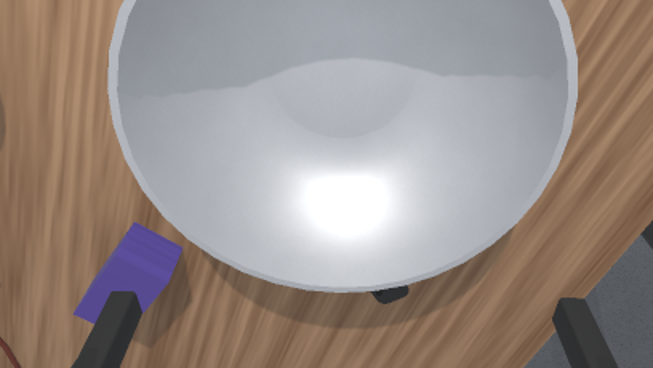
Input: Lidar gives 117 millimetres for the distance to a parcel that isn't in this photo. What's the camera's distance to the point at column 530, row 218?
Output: ~253 millimetres
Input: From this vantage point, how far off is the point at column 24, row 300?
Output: ~299 millimetres
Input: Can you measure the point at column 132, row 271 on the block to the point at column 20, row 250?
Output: ~78 millimetres
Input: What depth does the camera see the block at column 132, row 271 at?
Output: ~247 millimetres
